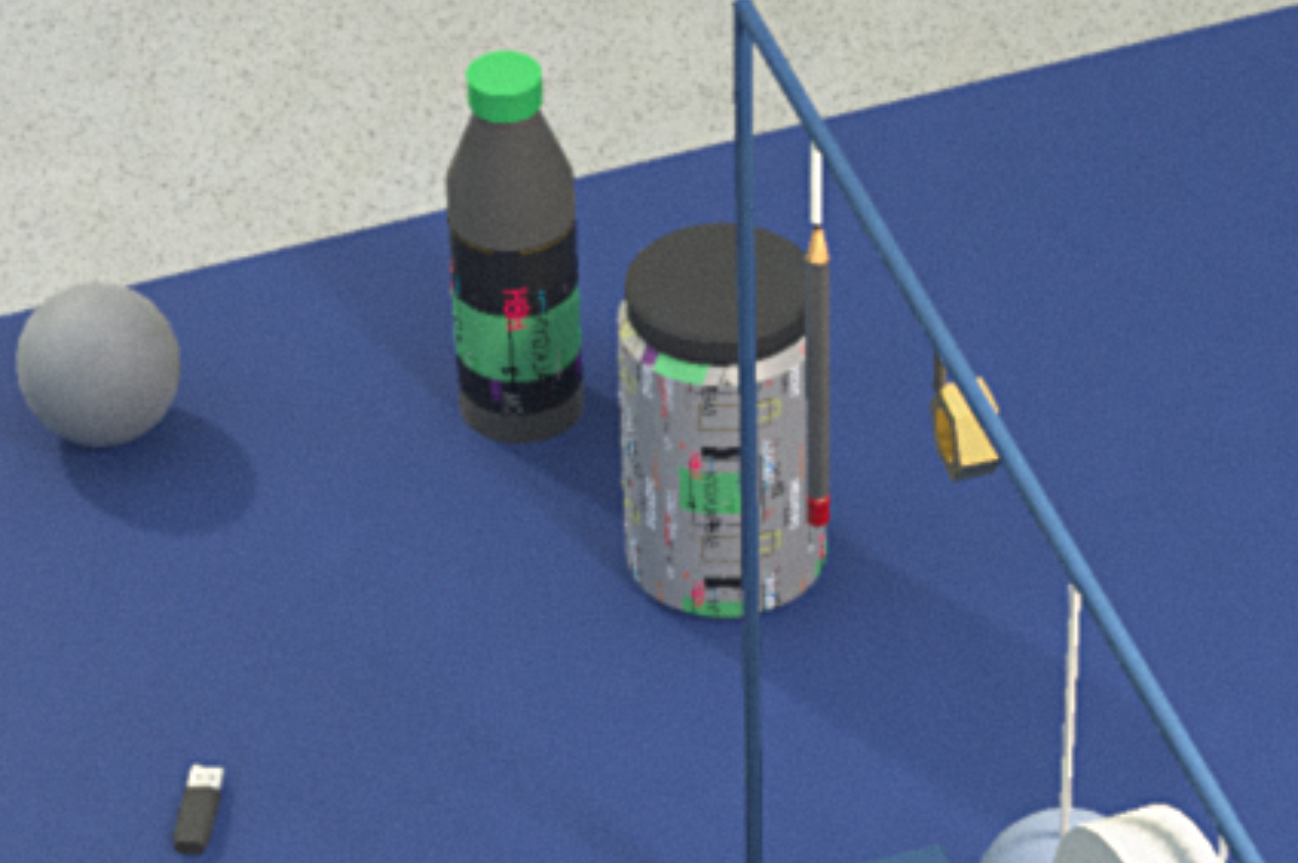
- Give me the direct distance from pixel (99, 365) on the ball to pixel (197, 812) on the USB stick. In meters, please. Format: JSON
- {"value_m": 0.23}
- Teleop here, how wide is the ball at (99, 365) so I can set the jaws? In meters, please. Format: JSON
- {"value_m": 0.07}
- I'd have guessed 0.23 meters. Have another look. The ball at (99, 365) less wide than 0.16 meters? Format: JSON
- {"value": true}
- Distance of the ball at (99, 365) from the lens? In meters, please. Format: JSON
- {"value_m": 2.15}
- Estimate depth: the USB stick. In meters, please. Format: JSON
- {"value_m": 2.03}
